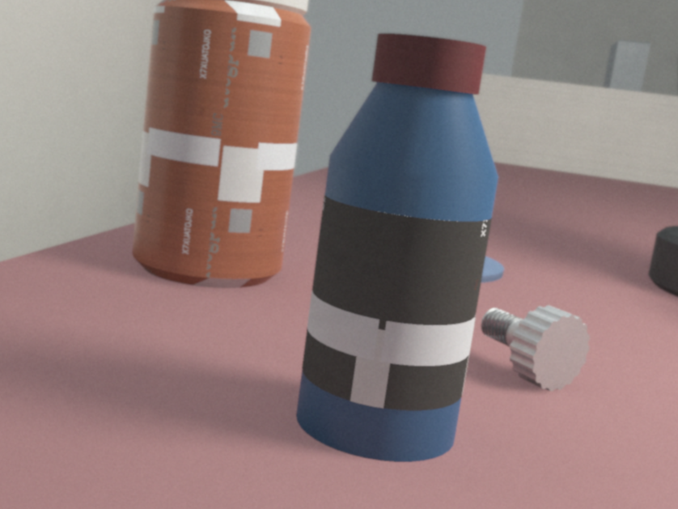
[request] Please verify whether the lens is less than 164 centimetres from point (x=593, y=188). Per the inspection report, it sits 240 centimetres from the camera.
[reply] No.
